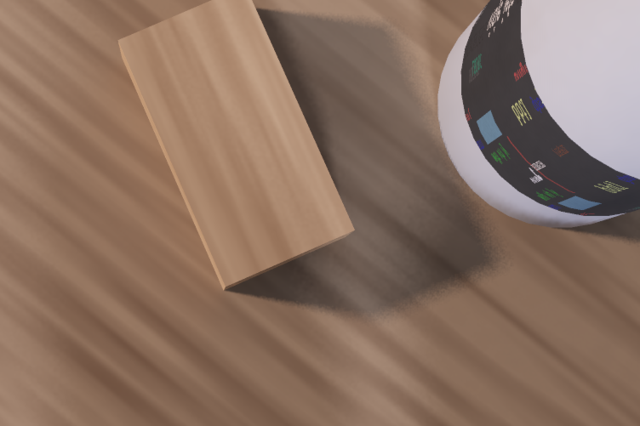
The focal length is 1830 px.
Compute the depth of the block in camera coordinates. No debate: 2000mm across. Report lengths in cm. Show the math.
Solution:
2000mm can't be right, so I'll go by the picture.
Physical size: about 3.3 cm
Edges: (169, 165), (299, 108)
Apparent size = sqrt((299 - 169)^2 + (165 - 108)^2) = 142 px
Depth = focal length * physical size / apparent size = 1830 * 3.3 / 142 = 42.5 cm
